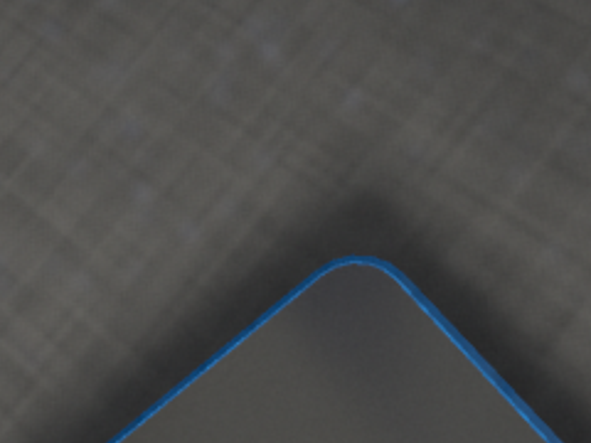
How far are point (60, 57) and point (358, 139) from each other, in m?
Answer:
Approximately 0.064 meters.
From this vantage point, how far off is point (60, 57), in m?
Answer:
Approximately 0.168 meters.
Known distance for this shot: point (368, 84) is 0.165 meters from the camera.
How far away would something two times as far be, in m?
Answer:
0.33 meters.
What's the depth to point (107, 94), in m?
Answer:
Approximately 0.176 meters.
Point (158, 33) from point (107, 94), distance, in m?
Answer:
Approximately 0.017 meters.
